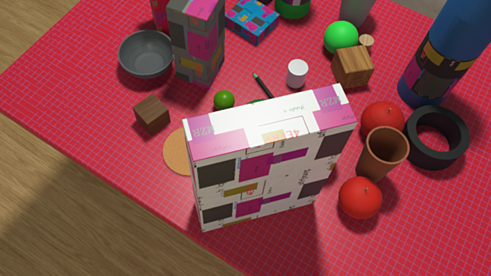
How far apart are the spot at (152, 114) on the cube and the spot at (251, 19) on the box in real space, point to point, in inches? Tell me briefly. Roughly 11.6 inches.
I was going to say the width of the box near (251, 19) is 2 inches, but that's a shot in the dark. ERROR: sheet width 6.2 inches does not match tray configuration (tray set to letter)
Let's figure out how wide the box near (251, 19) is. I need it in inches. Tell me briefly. Maybe 3.7 inches.
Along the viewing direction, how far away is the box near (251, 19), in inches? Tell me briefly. Somewhere near 36.1 inches.
